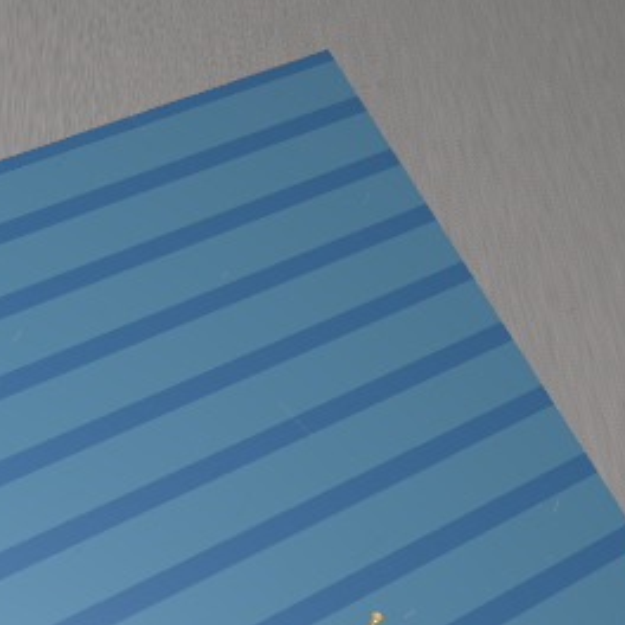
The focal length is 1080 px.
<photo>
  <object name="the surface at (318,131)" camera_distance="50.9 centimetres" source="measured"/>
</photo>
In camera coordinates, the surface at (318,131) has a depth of 50.9 centimetres.
